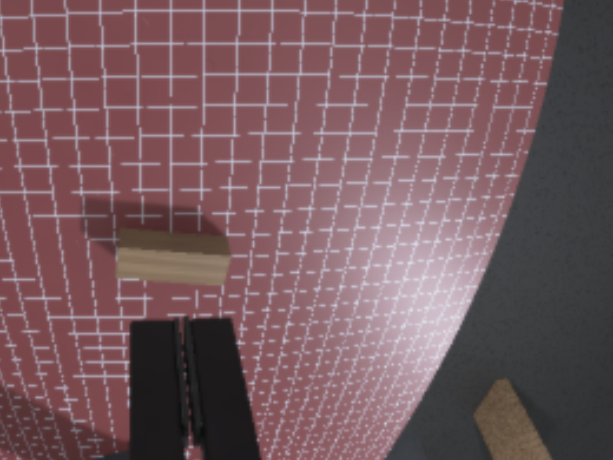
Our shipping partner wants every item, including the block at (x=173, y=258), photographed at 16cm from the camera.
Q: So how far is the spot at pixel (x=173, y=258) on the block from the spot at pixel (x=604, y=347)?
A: about 283.9cm
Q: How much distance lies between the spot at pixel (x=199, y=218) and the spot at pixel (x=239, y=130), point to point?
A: about 4.7cm
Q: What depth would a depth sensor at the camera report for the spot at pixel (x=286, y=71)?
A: about 19.9cm
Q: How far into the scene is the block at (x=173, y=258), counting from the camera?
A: about 22cm
